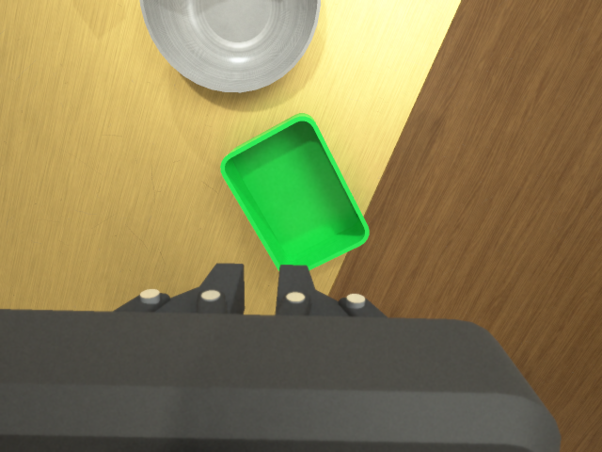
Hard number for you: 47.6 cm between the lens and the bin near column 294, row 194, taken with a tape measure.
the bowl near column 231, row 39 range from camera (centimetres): 42.6
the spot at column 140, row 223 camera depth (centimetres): 48.9
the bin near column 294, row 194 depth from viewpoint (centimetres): 47.6
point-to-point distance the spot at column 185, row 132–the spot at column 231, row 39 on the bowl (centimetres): 10.7
